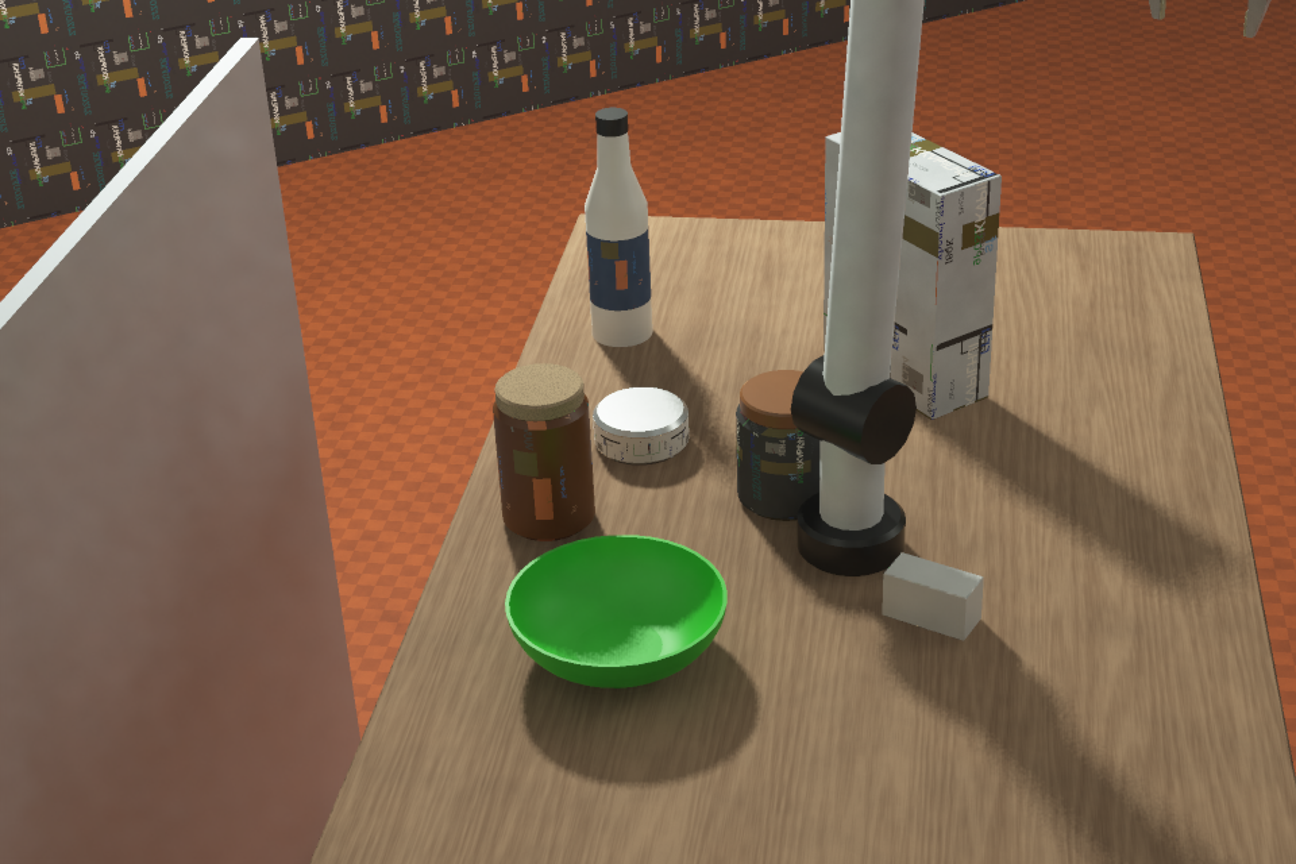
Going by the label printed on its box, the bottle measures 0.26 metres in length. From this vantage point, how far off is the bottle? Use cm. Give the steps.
True size = 26.0 cm (given)
Edges: (611, 108), (623, 345)
Size in pixels = √((623 − 611)² + (345 − 108)²) = 237 px
Focal length ≈ 1990 px
Distance from the camera = focal length × true size ÷ size in pixels = 1990 × 26.0 ÷ 237 = 218.3 cm
